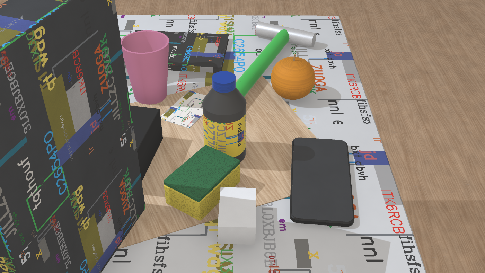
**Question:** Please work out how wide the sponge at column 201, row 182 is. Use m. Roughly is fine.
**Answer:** That'd be about 0.06 m.

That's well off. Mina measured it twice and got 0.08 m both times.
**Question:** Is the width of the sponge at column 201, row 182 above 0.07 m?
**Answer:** yes

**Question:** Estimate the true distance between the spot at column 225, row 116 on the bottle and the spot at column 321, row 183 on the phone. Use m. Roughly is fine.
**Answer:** 0.19 m

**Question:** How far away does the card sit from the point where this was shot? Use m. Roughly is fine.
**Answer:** It's 1.05 m away.

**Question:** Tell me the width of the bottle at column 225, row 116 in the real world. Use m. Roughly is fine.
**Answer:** 0.07 m wide.

